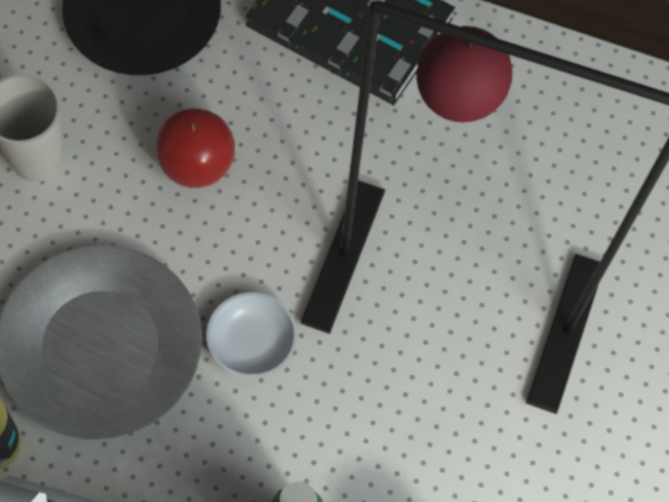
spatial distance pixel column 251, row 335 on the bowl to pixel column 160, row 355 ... 0.1 m
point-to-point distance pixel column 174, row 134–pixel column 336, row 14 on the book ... 0.2 m
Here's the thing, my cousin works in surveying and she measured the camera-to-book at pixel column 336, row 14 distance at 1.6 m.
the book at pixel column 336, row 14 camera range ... 1.6 m
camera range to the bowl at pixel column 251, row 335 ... 1.5 m
